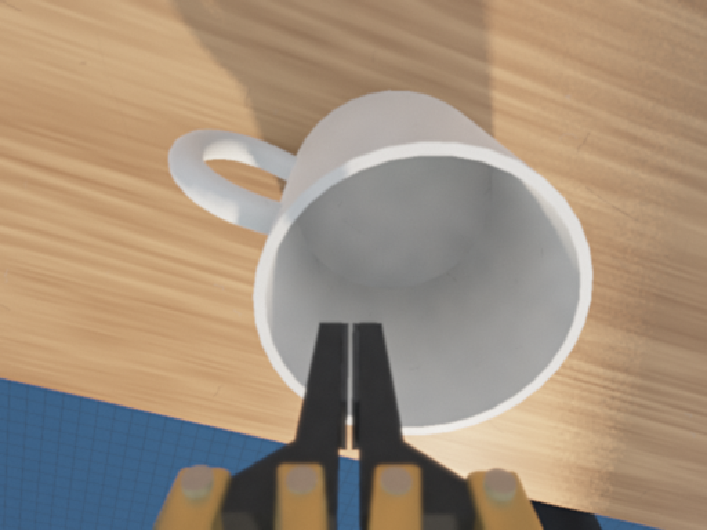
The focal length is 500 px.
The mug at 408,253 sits 0.226 m from the camera.
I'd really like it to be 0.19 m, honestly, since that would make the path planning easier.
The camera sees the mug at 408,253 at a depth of 0.226 m.
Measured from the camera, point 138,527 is 1.731 m away.
